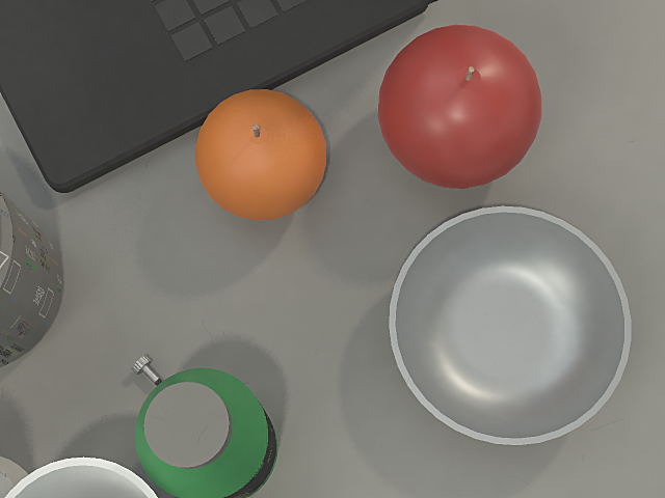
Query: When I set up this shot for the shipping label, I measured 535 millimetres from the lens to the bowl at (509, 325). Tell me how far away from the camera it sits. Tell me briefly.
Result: The camera is separated from the bowl at (509, 325) by 535 millimetres.
